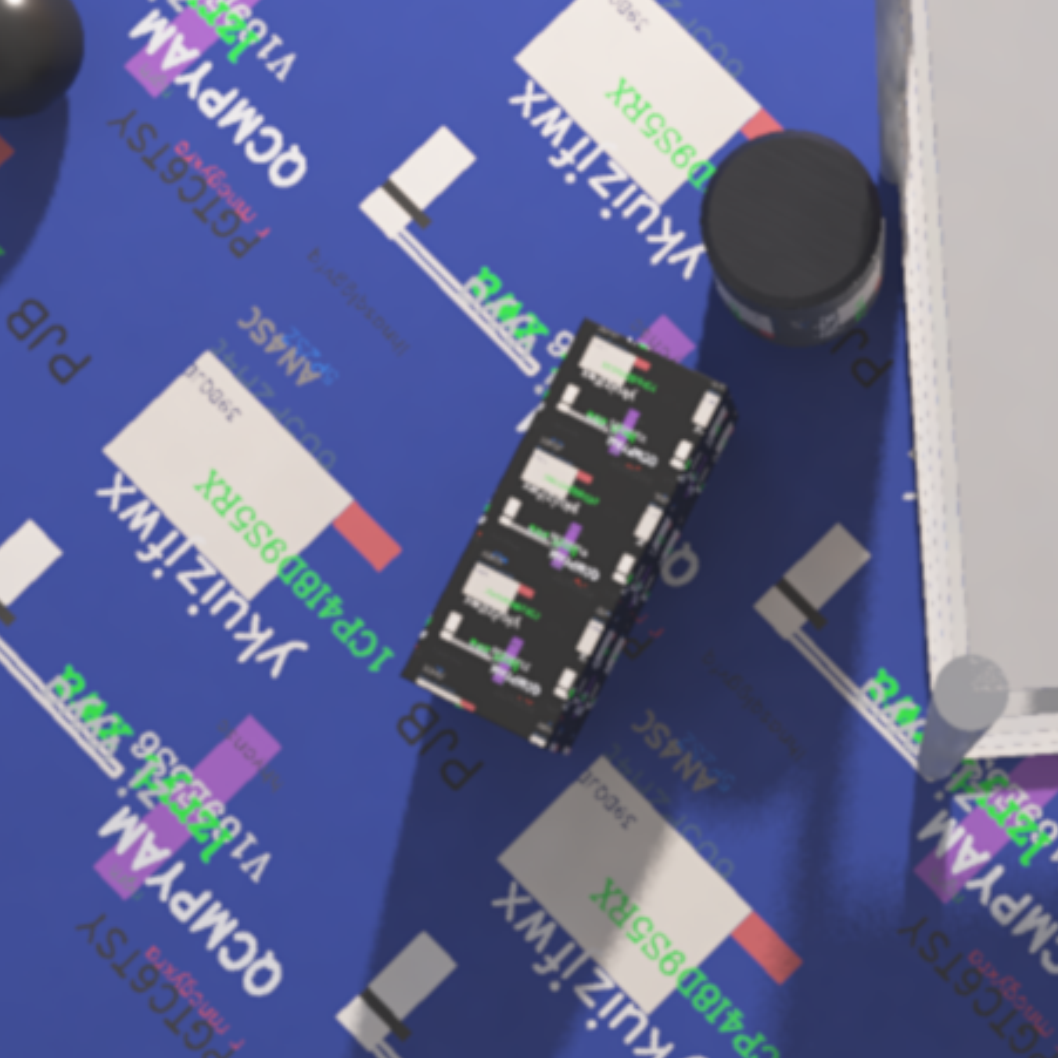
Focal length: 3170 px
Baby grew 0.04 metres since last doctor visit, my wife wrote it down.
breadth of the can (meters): 0.07
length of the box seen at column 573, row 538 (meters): 0.16
